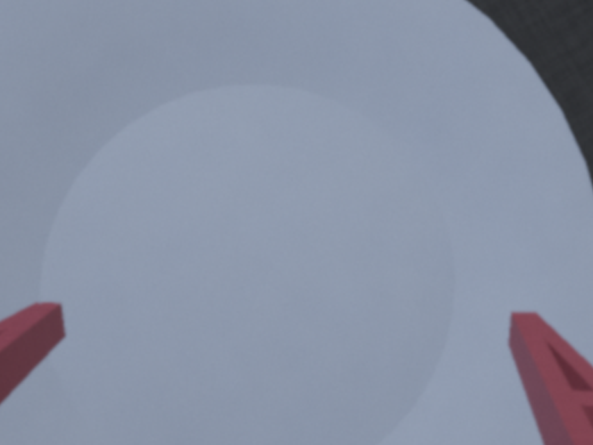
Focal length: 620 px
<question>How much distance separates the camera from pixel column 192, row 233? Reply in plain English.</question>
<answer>It's about 235 millimeters away.</answer>
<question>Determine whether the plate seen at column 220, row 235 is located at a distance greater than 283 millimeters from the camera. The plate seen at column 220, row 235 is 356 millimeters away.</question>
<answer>yes</answer>
